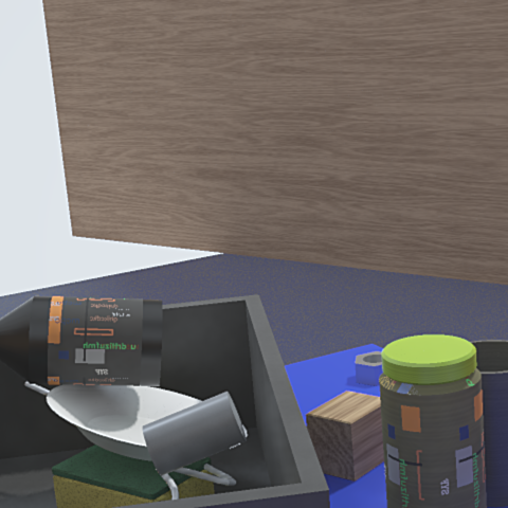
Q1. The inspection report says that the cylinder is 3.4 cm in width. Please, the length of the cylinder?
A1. Approximately 6.2 cm.

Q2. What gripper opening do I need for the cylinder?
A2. 3.4 cm.

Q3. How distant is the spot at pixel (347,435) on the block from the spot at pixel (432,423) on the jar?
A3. Approximately 14.9 cm.

